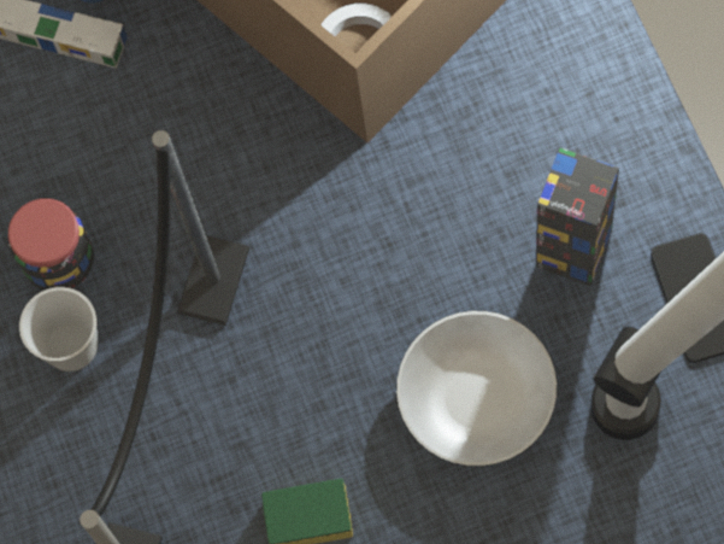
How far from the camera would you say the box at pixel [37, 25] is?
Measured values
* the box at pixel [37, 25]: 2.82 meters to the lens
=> 2.82 meters
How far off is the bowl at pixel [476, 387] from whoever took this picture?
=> 2.68 meters
